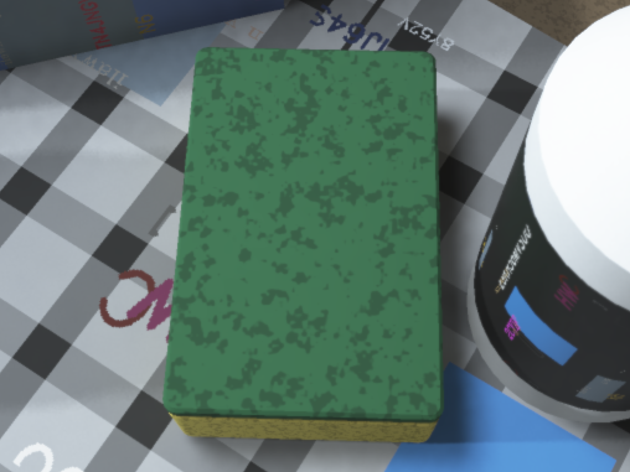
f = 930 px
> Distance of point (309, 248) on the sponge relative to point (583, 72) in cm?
About 9.4 cm.
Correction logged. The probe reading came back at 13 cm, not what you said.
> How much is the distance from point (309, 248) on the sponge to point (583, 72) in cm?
13 cm.
